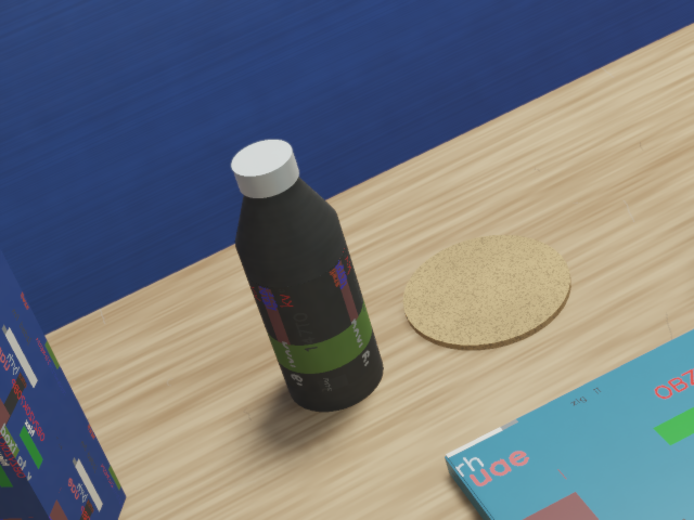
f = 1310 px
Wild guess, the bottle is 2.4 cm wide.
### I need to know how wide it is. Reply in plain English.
It measures about 5.2 cm.

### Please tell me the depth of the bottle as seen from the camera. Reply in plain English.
Depth: 63.9 cm.

